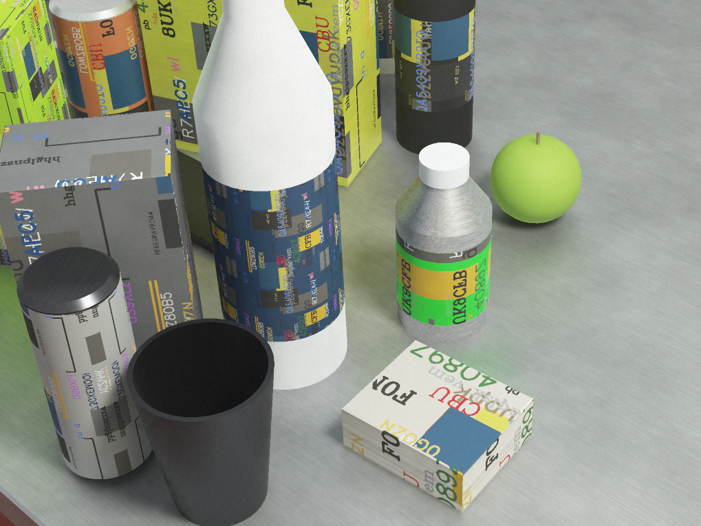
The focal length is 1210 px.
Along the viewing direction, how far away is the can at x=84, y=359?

63.2 cm from the camera.

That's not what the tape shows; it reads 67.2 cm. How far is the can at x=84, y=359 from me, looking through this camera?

Using the given value, 67.2 cm.

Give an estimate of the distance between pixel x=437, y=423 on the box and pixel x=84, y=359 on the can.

20.8 cm

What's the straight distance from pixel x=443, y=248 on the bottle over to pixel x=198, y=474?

I get 21.5 cm.

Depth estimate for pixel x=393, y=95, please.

107.2 cm.

